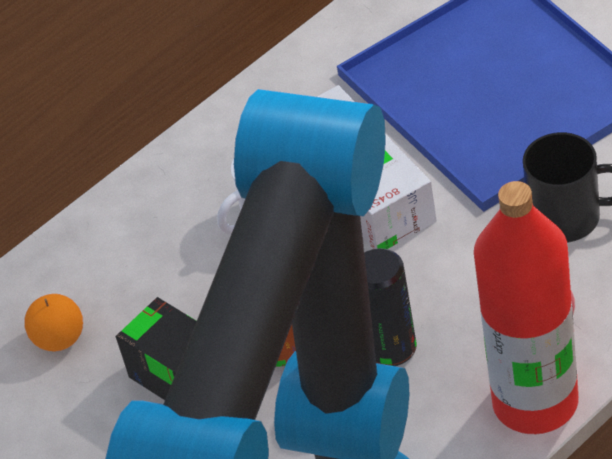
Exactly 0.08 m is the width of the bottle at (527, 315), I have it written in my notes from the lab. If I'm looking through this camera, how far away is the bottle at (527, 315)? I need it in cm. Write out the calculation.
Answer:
Physical size ≈ 8.0 cm (from the question)
Endpoints: (480, 313), (571, 302)
Size in pixels = sqrt((571 - 480)^2 + (313 - 302)^2) = 92 px
Focal length ≈ 2210 px
Depth = focal length * physical size / size in pixels = 2210 * 8.0 / 92 = 192.2 cm
